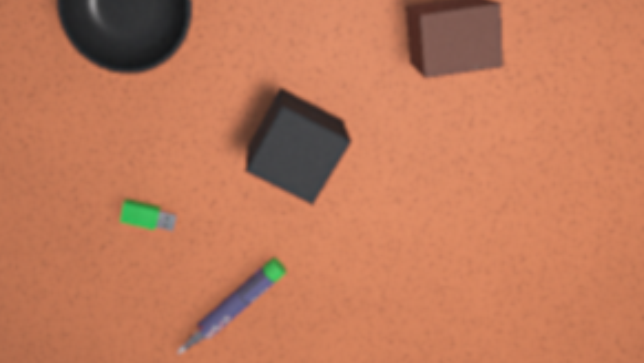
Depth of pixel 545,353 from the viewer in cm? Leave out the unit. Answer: 49.3
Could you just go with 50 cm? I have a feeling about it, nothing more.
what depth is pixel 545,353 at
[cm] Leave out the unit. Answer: 49.3
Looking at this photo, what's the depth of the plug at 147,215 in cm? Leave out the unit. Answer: 41.4
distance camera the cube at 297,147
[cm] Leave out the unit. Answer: 36.6
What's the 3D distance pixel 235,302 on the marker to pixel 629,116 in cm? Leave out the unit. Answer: 28.5
